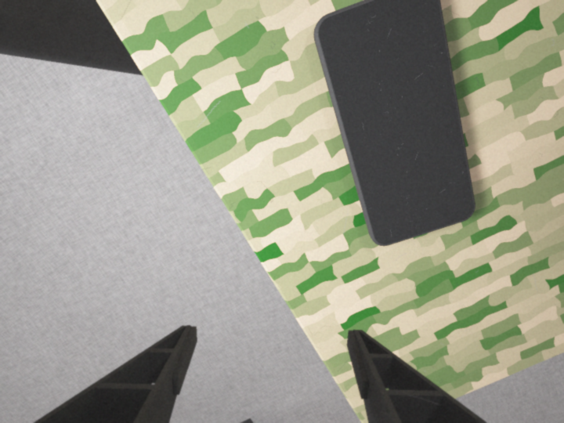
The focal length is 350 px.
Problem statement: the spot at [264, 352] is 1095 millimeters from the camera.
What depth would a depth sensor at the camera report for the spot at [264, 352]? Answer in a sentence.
It's 1095 millimeters away.
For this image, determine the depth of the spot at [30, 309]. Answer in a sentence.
The camera is 1020 millimeters from the spot at [30, 309].
